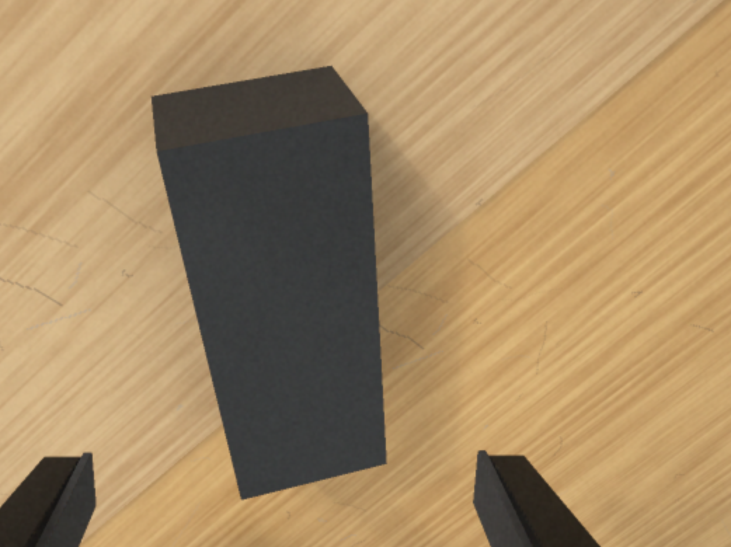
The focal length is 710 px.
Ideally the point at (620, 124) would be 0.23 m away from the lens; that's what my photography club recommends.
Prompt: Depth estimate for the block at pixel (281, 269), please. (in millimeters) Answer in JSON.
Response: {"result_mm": 135}

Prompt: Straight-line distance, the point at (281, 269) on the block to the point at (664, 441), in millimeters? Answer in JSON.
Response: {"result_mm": 178}

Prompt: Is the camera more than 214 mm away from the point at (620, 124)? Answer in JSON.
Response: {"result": false}

